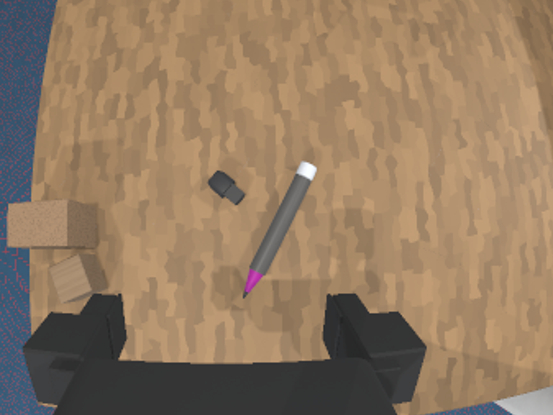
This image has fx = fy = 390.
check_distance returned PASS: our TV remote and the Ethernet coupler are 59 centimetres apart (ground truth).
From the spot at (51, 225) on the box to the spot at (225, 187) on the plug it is 17 centimetres.
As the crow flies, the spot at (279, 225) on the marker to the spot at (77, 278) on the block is 20 centimetres.
